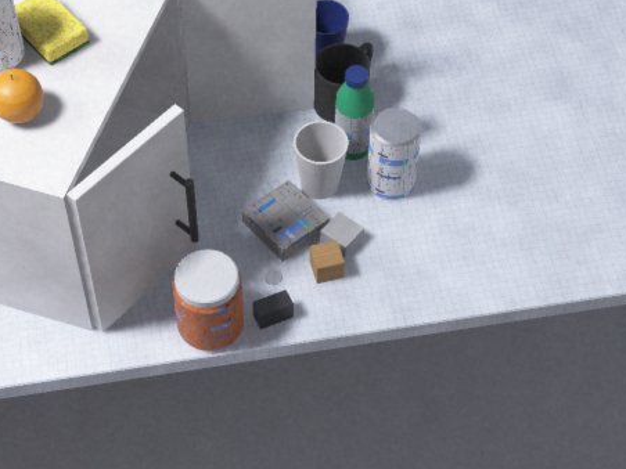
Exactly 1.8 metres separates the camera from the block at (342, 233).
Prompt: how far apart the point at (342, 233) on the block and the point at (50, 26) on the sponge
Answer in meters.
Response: Straight line: 0.43 metres.

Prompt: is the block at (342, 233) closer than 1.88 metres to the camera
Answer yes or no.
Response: Yes.

